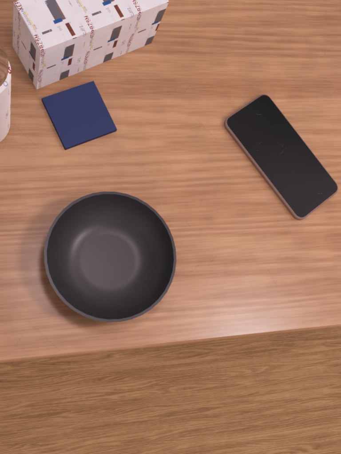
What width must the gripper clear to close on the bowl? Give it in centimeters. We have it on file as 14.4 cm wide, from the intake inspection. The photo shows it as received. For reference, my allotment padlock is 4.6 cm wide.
14.4 cm
